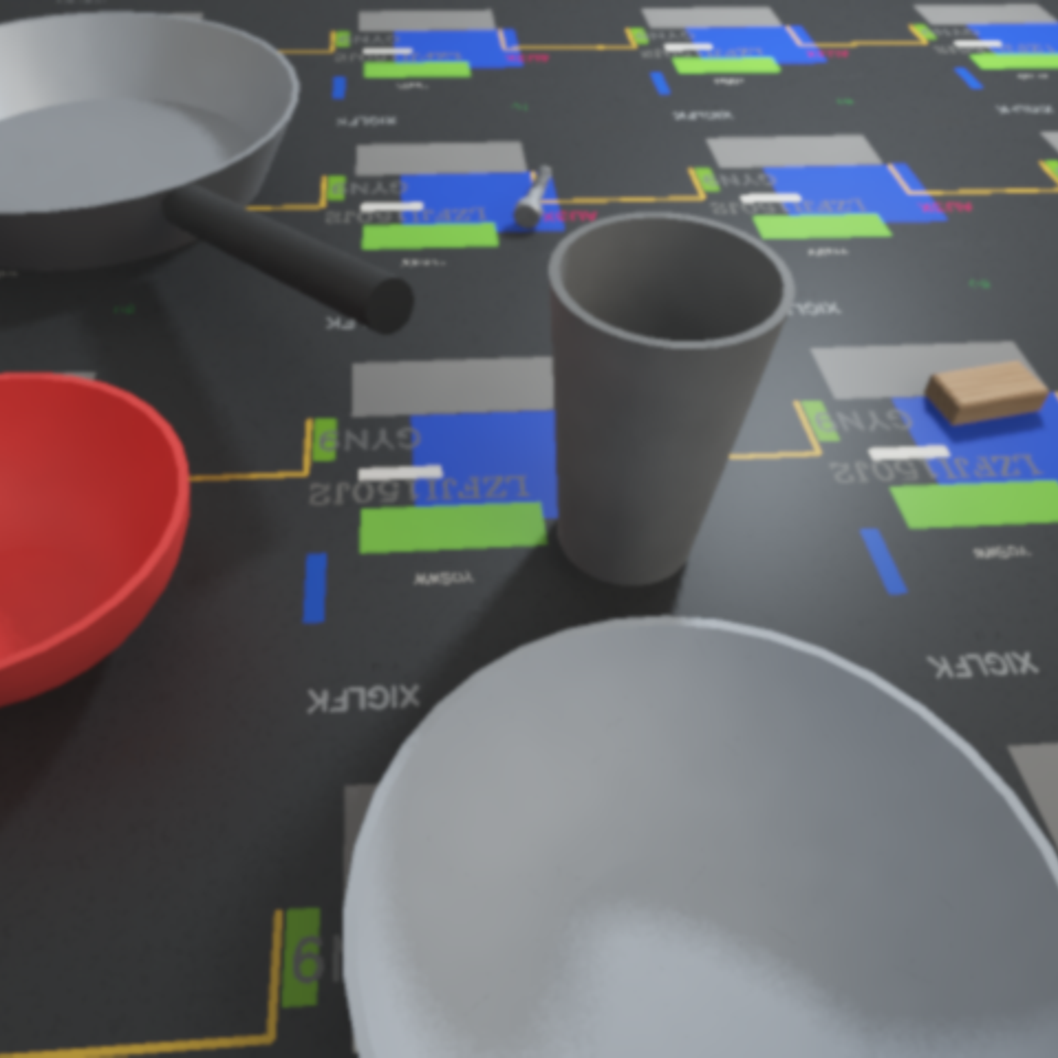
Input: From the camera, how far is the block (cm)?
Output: 42.7 centimeters.
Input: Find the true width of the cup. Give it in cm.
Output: 6.3 centimeters.
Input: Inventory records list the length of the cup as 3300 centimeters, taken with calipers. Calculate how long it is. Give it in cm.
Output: Roughly 12.4 centimeters. The 3300 centimeters figure must have the wrong number or unit.
